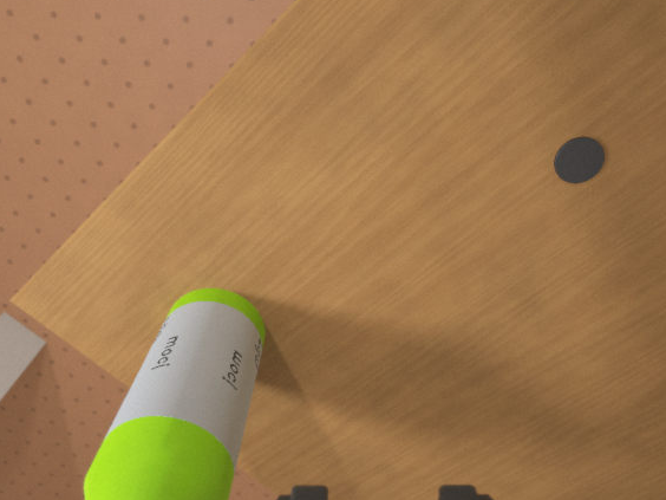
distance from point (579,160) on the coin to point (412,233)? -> 9.8 cm.
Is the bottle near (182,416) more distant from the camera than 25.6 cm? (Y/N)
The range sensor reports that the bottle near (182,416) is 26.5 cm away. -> Y.
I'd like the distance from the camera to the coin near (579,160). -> 31.4 cm.
